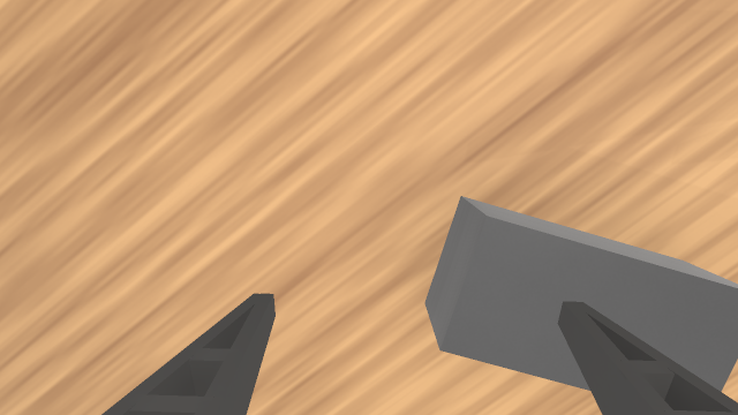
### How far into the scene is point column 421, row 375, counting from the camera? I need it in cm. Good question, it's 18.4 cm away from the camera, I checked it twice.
18.4 cm

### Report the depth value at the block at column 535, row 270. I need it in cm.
13.5 cm

